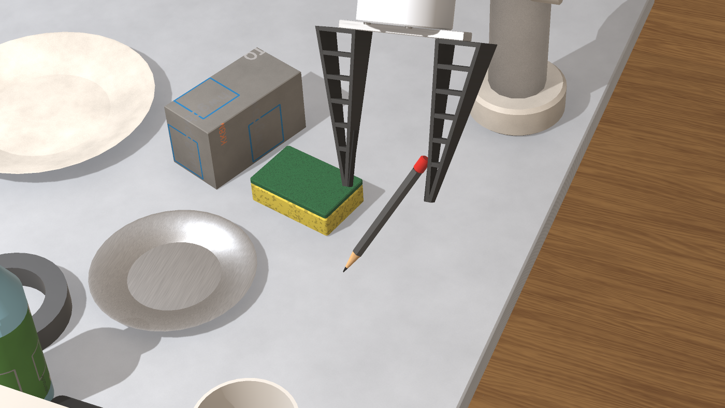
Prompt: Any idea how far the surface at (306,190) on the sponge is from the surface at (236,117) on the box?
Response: about 10.1 centimetres

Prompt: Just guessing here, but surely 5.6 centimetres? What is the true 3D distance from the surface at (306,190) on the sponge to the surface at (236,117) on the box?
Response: about 10.1 centimetres

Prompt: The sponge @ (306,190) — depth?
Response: about 132.5 centimetres

